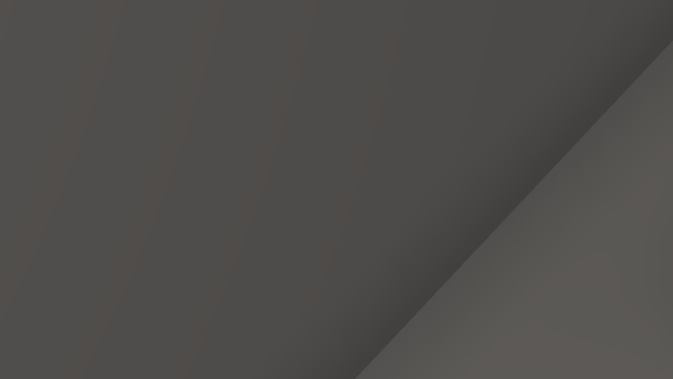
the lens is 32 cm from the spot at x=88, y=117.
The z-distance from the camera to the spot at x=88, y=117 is 32 cm.
